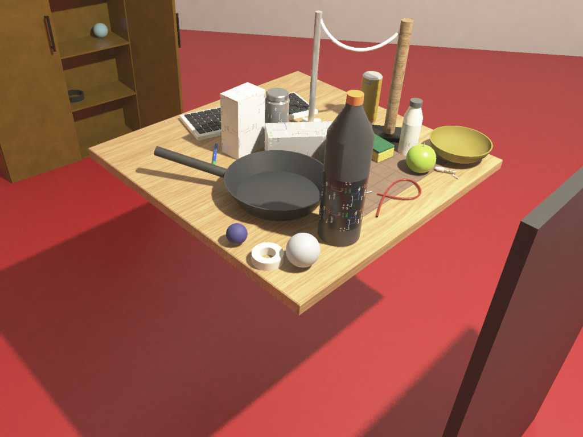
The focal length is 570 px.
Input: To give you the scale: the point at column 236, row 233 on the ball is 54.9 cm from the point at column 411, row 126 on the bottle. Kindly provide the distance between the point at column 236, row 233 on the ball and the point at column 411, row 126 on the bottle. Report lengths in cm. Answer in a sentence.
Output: In the real scene, the point at column 236, row 233 on the ball and the point at column 411, row 126 on the bottle are separated by 54.9 cm, point to point.
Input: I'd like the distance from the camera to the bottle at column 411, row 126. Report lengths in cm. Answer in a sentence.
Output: The camera is separated from the bottle at column 411, row 126 by 138.6 cm.
